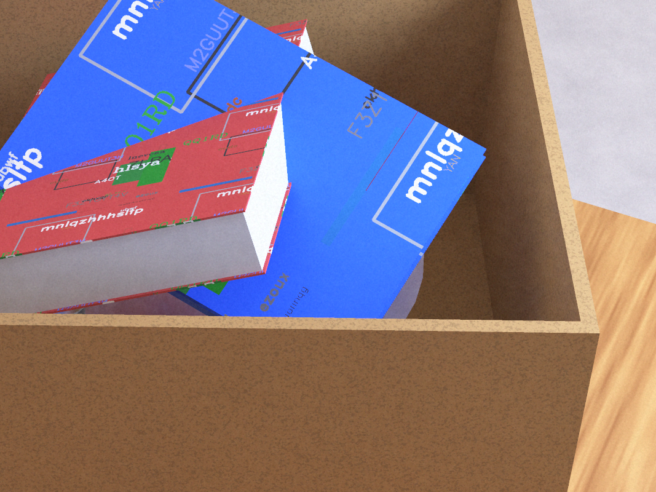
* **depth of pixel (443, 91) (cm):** 124.5
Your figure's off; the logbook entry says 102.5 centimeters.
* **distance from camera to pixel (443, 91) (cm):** 102.5
